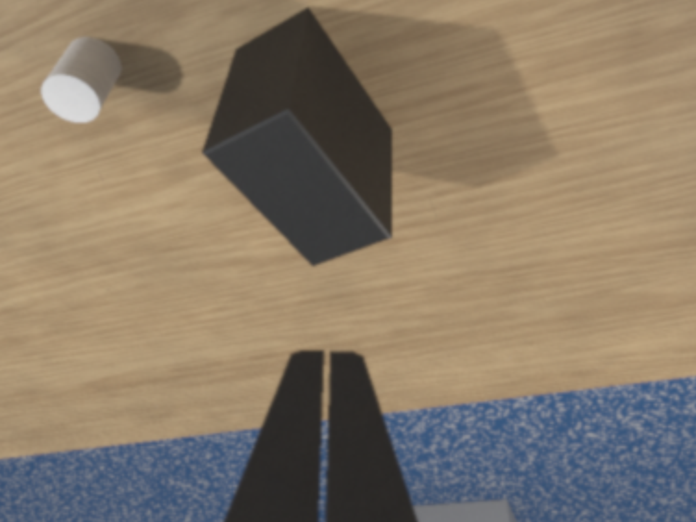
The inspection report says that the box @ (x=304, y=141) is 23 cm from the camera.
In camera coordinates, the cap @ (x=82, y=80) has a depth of 27 cm.
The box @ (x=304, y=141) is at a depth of 23 cm.
